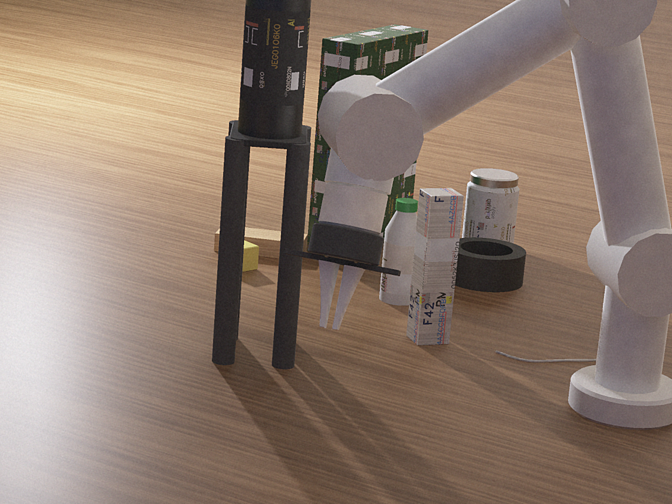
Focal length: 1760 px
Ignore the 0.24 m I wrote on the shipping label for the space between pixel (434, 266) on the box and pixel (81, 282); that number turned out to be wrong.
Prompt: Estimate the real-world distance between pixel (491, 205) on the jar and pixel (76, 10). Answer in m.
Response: 2.28

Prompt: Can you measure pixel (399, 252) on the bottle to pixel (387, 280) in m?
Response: 0.04

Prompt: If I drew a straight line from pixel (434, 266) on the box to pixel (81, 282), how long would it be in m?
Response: 0.5

